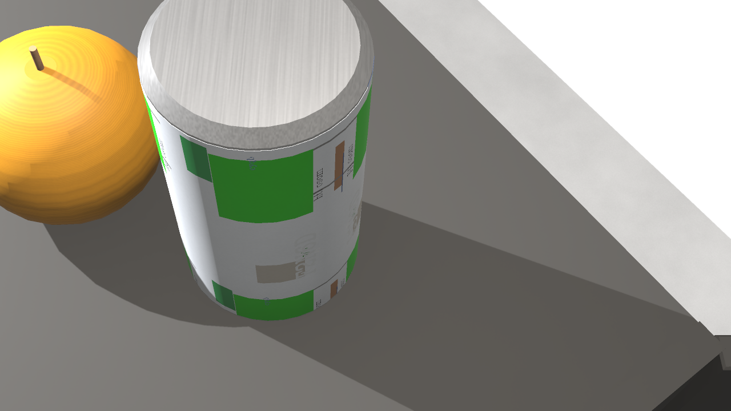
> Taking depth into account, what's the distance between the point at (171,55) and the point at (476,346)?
about 0.162 metres
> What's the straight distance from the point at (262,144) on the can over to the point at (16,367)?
about 0.152 metres
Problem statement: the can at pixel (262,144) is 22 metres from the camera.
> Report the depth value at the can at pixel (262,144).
That 22 metres doesn't fit this picture. I'd estimate 0.241 metres.
